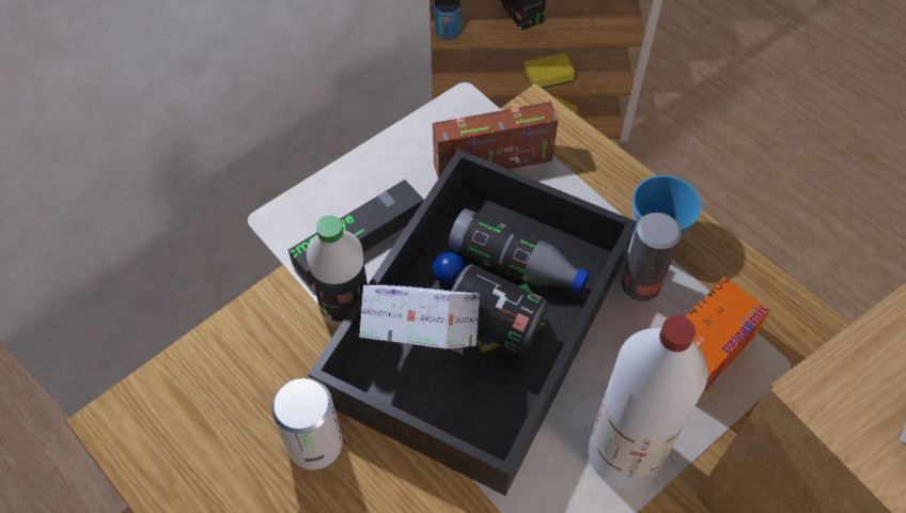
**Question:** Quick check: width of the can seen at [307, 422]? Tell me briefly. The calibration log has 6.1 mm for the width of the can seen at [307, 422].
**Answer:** 6.1 mm can't be right. It looks like about 6.1 cm.

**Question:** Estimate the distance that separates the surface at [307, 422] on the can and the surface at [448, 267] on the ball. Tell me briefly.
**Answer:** Close to 29.8 cm.

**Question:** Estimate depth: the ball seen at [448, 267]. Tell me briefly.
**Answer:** Somewhere near 118.7 cm.

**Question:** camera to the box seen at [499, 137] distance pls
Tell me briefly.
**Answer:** It's about 126.1 cm away.

